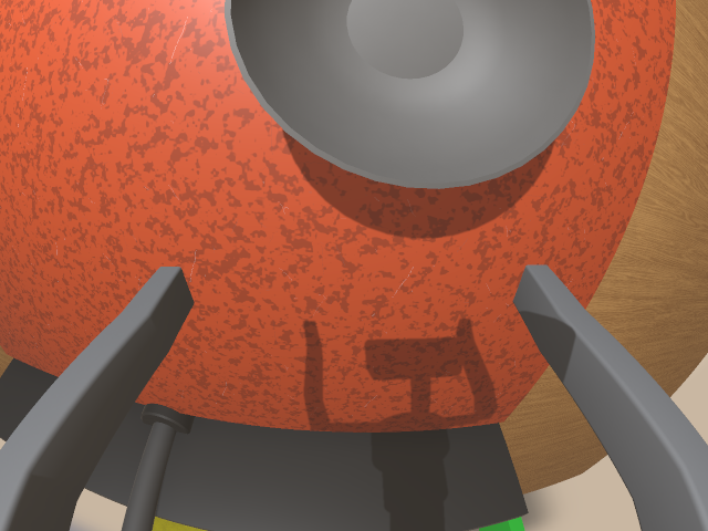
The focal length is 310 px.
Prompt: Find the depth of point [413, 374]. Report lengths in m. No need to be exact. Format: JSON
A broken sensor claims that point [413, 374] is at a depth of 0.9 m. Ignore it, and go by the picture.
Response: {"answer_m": 0.34}

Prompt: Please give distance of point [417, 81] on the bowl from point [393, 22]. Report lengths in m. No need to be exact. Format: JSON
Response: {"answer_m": 0.04}

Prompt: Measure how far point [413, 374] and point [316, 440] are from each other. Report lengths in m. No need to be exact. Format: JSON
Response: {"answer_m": 0.21}

